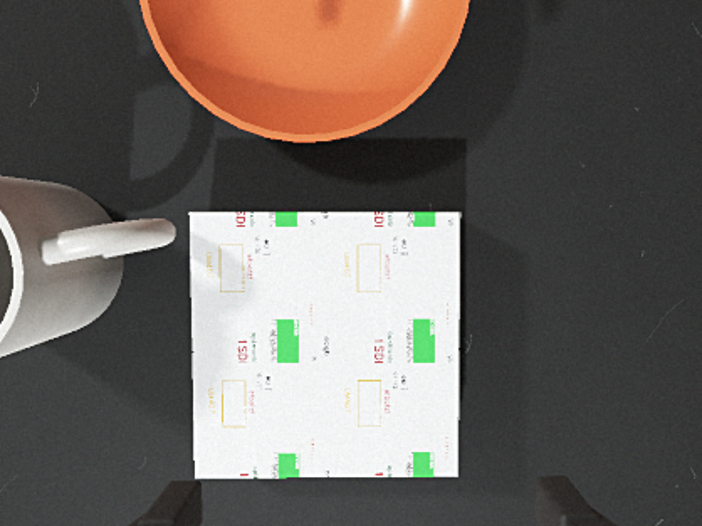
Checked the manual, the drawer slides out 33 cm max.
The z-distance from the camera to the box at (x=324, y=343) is 27 cm.
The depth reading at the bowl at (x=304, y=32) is 29 cm.
